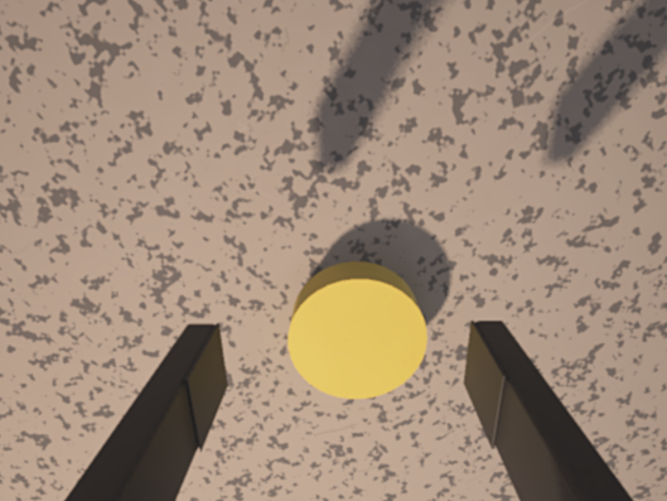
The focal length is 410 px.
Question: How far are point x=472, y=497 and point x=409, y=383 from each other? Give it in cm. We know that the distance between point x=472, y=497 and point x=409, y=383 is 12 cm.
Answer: 12 cm.

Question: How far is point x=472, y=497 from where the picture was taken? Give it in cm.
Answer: 29.9 cm.

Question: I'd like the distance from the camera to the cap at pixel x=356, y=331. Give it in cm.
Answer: 22 cm.

